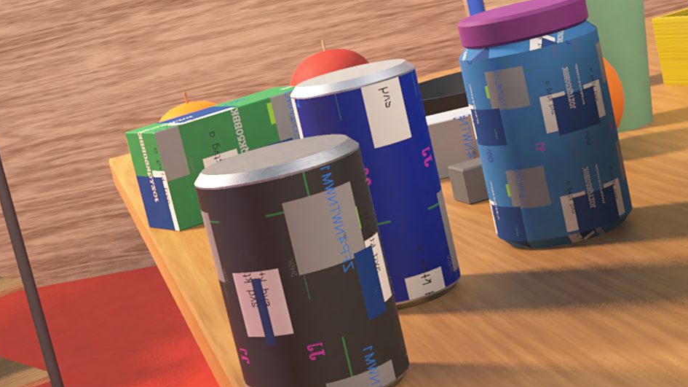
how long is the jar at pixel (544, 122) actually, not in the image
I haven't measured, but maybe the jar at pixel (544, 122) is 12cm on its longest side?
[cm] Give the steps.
Distance ≈ 90.0 cm
Opposite edges: (519, 2), (567, 242)
Span in pixels = √((567 − 519)² + (242 − 2)²) = 245 px
Focal length ≈ 1650 px
Real span = distance × span in pixels / focal length = 90.0 × 245 / 1650 = 13.4 cm
